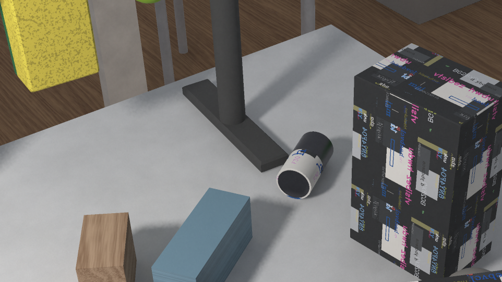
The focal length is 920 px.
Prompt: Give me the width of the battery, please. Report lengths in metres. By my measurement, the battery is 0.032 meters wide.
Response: 0.032

